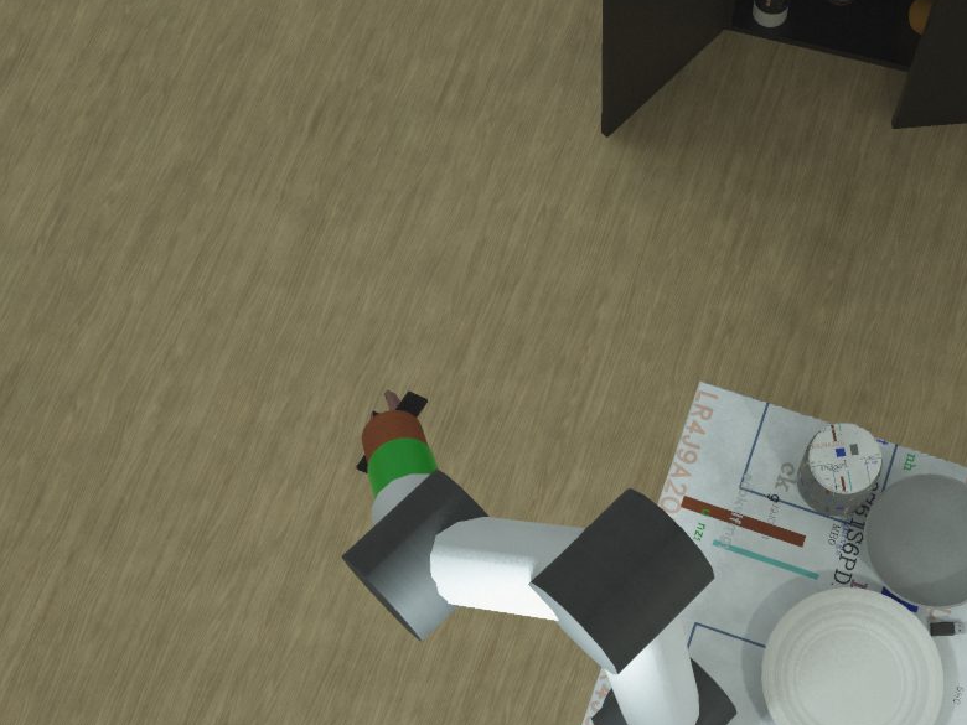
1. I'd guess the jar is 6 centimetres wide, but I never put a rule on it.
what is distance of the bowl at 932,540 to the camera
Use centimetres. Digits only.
192
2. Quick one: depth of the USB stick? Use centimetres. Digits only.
188
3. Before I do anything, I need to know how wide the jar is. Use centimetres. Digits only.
8
